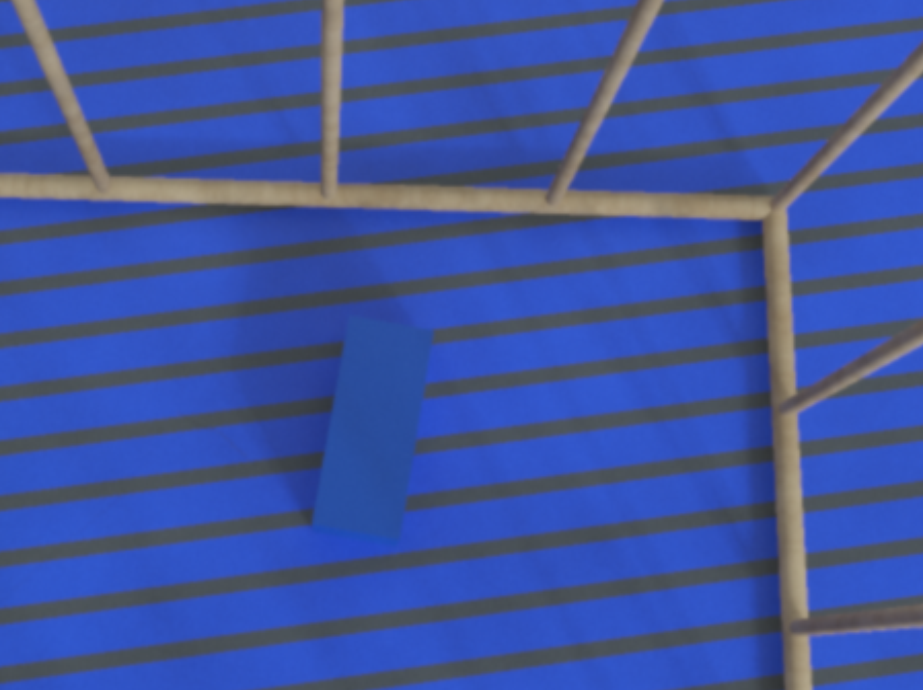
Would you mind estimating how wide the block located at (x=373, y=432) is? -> About 1.8 cm.
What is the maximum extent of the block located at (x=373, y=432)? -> About 4.5 cm.
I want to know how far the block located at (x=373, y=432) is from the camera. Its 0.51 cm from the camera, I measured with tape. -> That 0.51 cm doesn't fit this picture. I'd estimate 32.6 cm.
